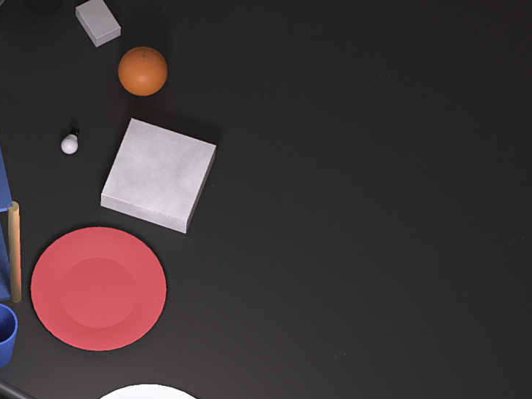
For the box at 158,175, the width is 14 centimetres.
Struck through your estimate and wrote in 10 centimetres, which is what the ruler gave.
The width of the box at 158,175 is 10 centimetres.
